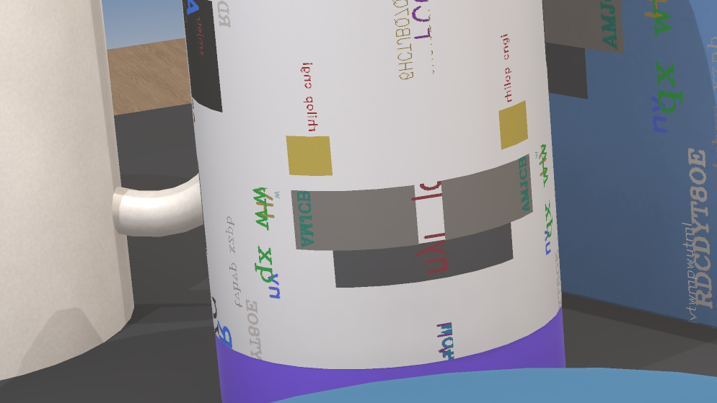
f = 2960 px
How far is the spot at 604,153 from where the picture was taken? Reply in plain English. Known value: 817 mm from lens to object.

It's 817 mm, as stated.

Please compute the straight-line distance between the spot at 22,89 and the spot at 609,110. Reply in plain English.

Straight line: 160 mm.

